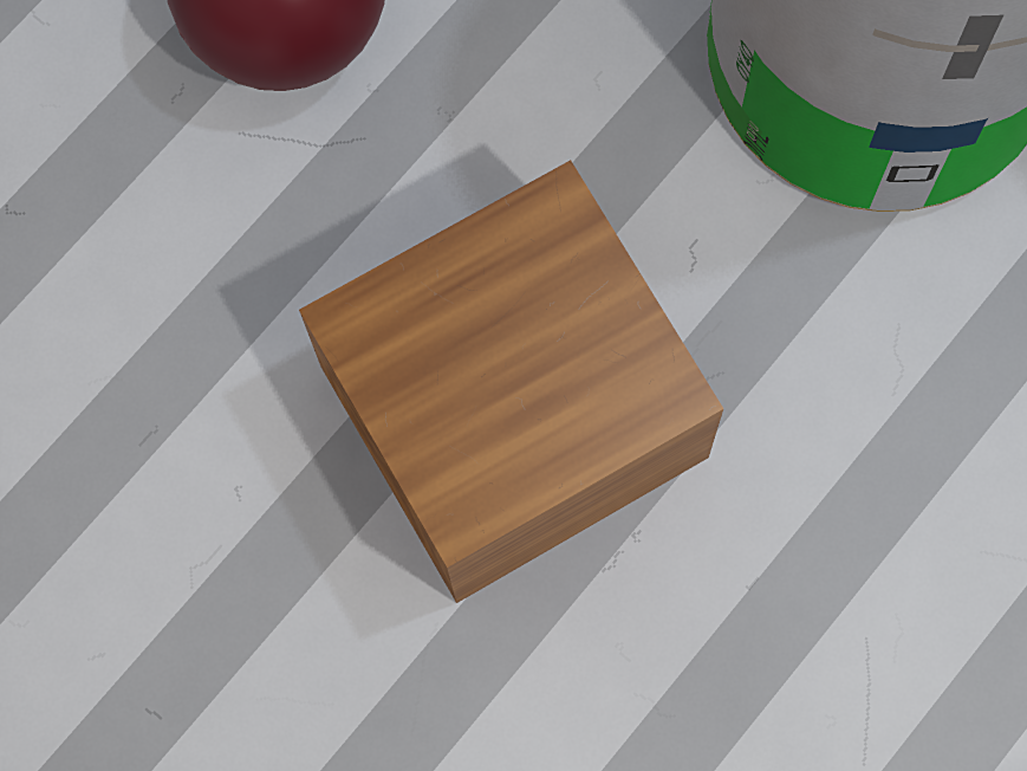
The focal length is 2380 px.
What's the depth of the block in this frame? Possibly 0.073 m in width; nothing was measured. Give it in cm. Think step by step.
Physical size ≈ 5.4 cm
Endpoints: (374, 458), (653, 297)
Size in the image = √((653 - 374)² + (458 - 297)²) = 322 px
Depth = focal length · physical size / size in the image = 2380 · 5.4 / 322 = 39.9 cm
